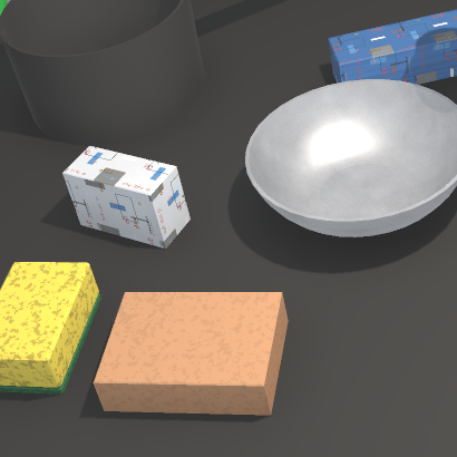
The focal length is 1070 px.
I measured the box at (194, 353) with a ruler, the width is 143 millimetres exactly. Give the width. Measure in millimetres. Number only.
143
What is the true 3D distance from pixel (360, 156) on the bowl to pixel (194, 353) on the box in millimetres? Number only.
305
